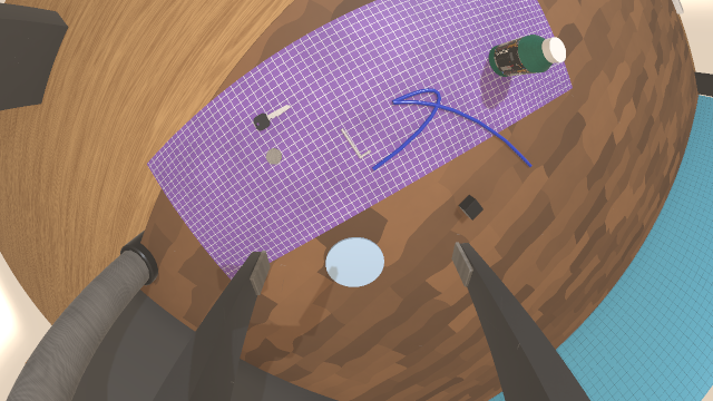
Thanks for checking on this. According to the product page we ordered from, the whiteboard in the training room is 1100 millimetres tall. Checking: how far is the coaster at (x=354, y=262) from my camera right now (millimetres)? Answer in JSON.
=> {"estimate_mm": 384}
